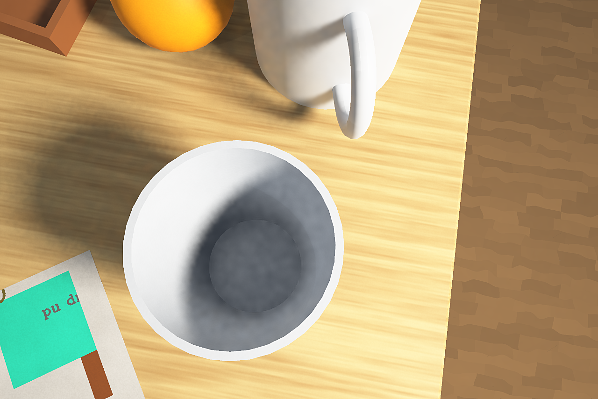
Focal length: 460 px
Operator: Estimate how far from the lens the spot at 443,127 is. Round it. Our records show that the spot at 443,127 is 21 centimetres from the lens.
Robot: 21 centimetres
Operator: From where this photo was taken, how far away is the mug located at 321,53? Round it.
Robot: 17 centimetres
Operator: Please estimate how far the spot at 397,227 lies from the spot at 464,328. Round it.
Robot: 66 centimetres
